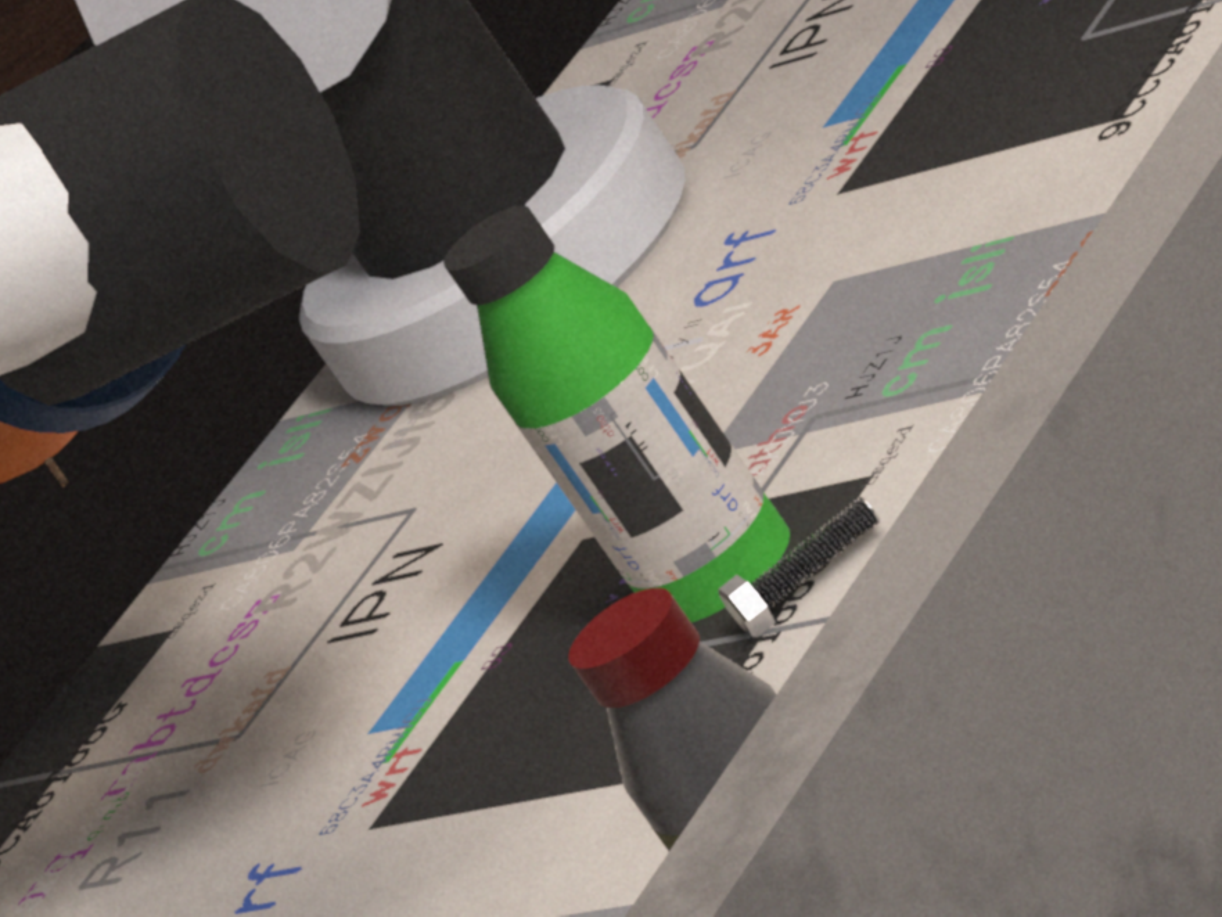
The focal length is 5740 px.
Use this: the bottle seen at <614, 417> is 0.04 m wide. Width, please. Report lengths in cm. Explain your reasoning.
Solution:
Real size: about 4.0 cm (given)
Answer: 4.0 cm
